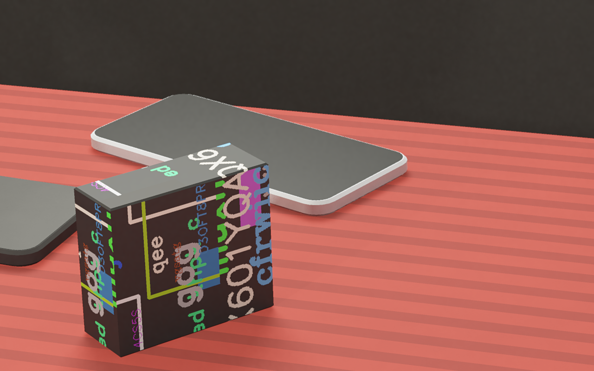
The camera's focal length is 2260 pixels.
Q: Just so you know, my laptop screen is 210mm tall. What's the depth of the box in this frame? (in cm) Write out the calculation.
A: Physical size ≈ 8.4 cm
Opposite edges: (81, 277), (270, 222)
Apparent size = √((270 − 81)² + (277 − 222)²) = 197 px
Distance from the camera = focal length × physical size / apparent size = 2260 × 8.4 / 197 = 96.4 cm
